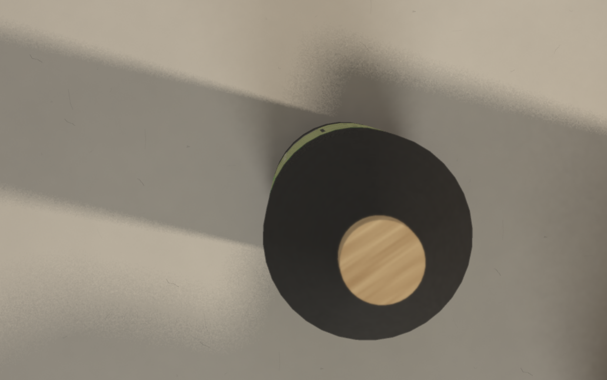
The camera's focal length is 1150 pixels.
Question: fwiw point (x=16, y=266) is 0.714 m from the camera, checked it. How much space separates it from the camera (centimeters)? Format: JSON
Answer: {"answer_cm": 71.4}

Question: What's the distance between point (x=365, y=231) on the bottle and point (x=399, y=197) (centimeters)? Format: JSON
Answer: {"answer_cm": 4.1}

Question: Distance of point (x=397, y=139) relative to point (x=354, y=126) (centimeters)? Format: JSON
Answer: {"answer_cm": 8.9}

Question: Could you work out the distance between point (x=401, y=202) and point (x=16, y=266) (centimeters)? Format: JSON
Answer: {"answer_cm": 35.5}

